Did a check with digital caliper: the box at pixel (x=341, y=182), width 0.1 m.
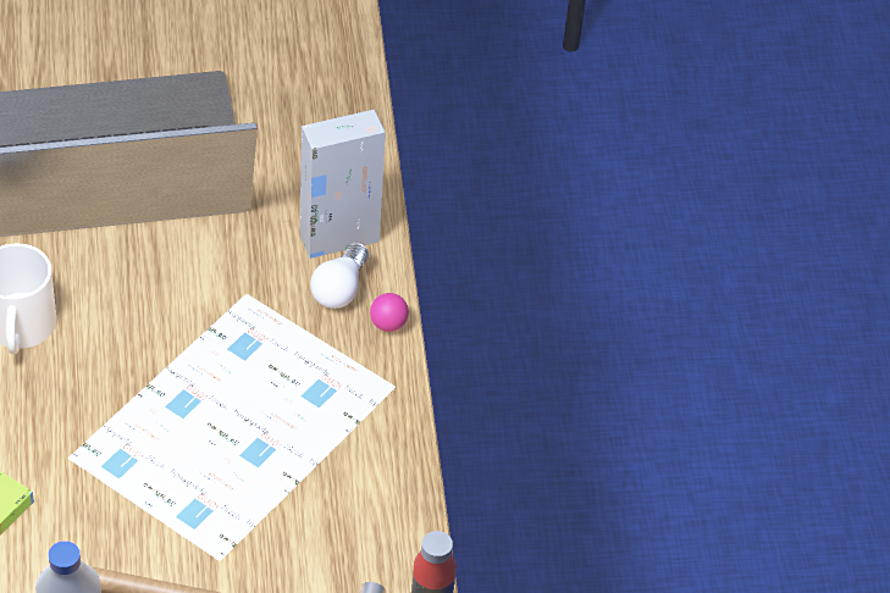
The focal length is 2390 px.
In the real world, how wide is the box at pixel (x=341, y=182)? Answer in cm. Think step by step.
Physical size = 10.0 cm, as given
There's nothing to calculate: the width is 10.0 cm.
